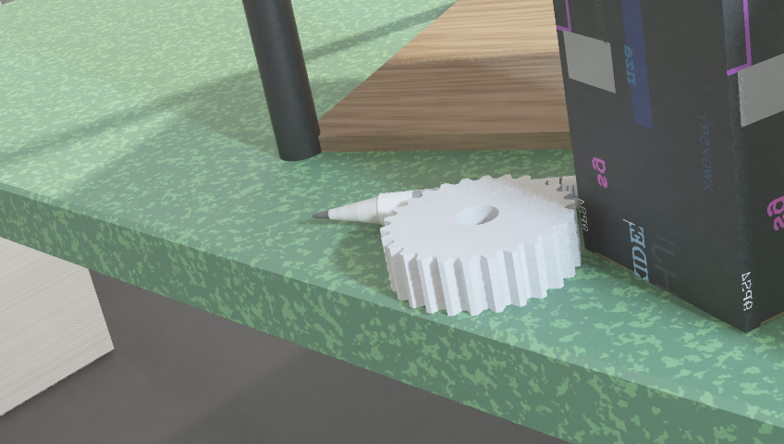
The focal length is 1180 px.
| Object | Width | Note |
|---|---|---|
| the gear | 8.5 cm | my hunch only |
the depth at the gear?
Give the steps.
Real span ≈ 5.5 cm
Edge pixels: (386, 259), (578, 231)
Span in pixels = √((578 - 386)² + (259 - 231)²) = 194 px
Distance = focal length · real span / span in pixels = 1180 · 5.5 / 194 = 33.5 cm
